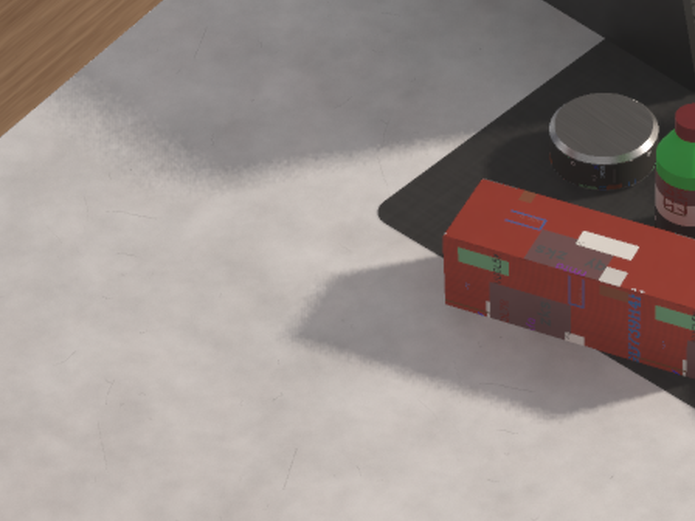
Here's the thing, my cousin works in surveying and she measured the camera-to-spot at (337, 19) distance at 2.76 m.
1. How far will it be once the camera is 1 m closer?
1.76 m
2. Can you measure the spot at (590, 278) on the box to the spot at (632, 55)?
0.35 m
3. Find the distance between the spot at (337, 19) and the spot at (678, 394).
0.52 m
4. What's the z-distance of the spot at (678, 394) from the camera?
2.42 m
